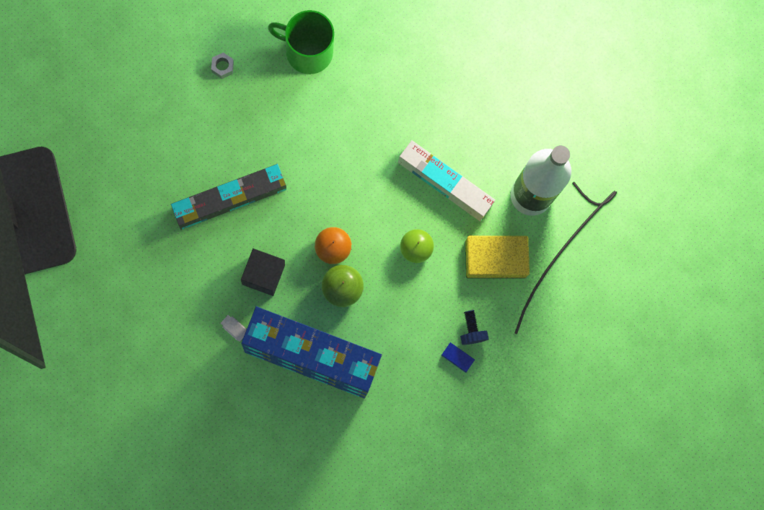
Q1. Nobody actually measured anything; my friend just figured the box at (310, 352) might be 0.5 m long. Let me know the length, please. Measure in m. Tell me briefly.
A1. close to 0.23 m

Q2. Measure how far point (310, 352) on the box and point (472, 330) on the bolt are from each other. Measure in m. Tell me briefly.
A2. I get 0.31 m.

